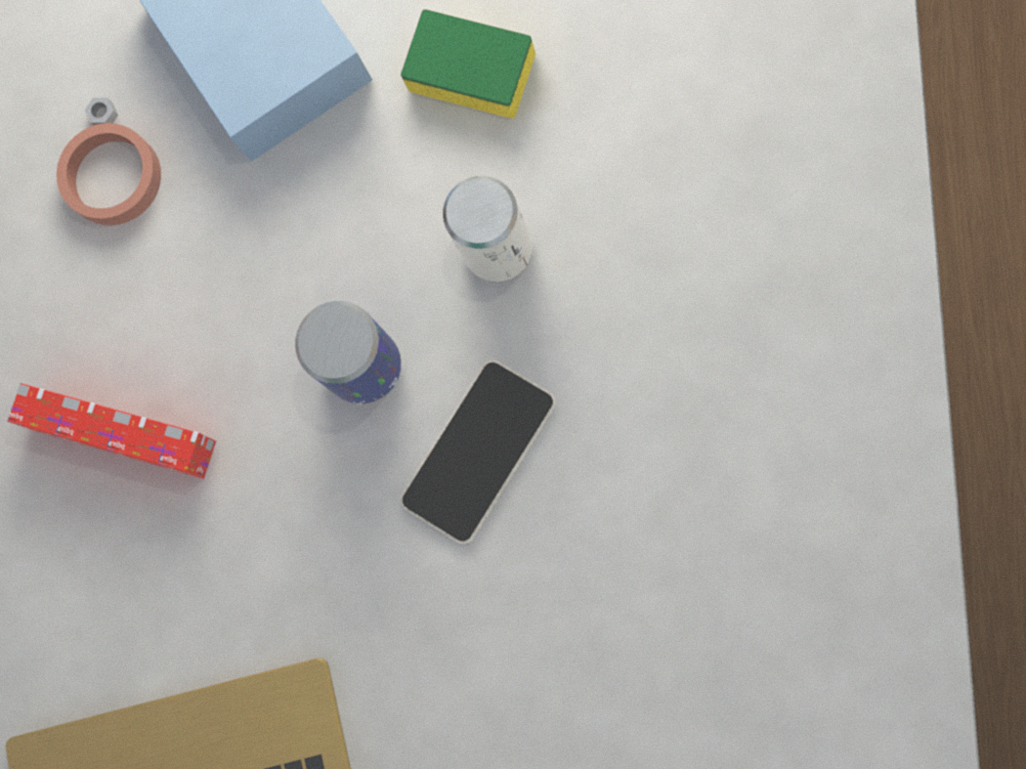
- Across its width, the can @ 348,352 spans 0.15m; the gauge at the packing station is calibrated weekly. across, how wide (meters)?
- 0.15m.
